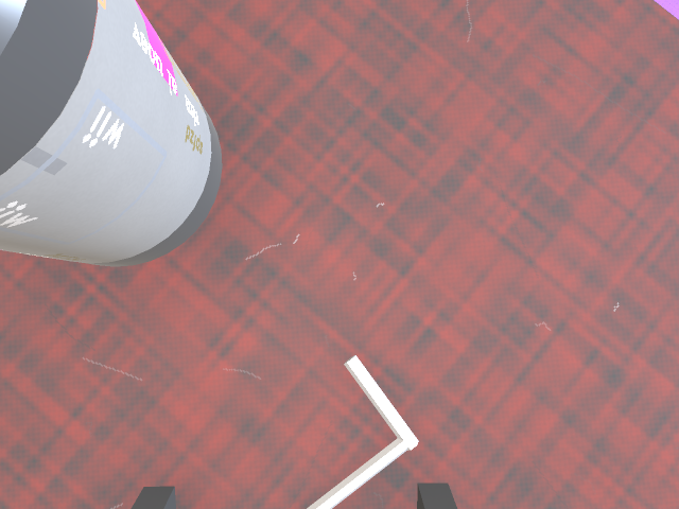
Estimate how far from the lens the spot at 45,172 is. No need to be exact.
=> Approximately 8 centimetres
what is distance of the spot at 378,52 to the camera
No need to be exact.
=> Approximately 16 centimetres
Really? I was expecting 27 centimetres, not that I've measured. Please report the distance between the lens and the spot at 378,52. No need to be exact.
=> Approximately 16 centimetres
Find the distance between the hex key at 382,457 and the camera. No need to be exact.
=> Approximately 15 centimetres
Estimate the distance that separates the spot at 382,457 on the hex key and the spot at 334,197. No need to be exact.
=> Approximately 8 centimetres
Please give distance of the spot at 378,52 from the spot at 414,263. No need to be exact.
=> Approximately 7 centimetres
